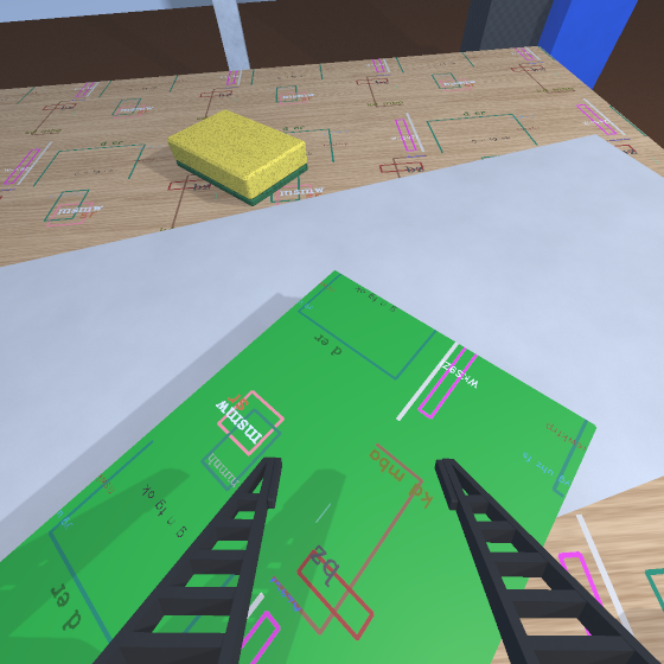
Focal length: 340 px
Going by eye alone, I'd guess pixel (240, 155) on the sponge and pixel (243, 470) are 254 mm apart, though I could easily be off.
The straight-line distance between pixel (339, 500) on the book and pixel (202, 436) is 67 mm.
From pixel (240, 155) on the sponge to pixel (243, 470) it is 259 mm.
